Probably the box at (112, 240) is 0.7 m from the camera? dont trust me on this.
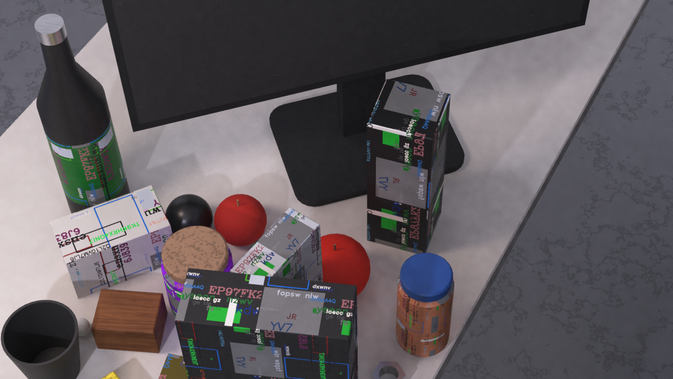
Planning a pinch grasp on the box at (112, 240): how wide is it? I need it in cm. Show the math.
Distance ≈ 134.9 cm
Edge pixels: (63, 260), (168, 220)
Apparent size = sqrt((168 - 63)^2 + (260 - 220)^2) = 112 px
Focal length ≈ 1200 px
Physical size = distance * apparent size / focal length = 134.9 * 112 / 1200 = 12.6 cm
